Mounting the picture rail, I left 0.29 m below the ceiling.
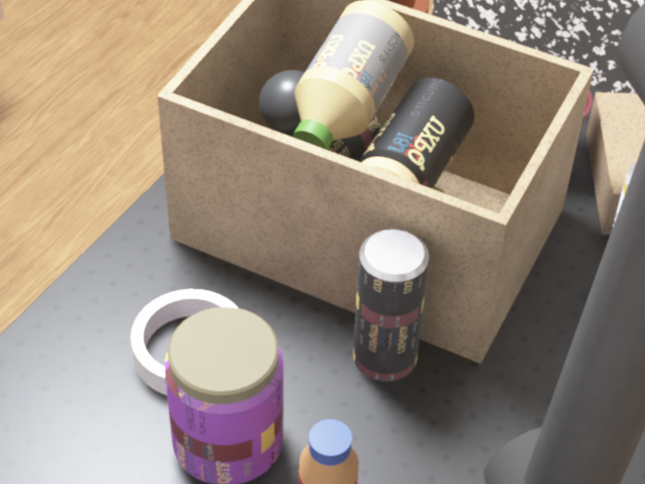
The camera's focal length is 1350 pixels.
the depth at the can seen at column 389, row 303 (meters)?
about 1.028 m

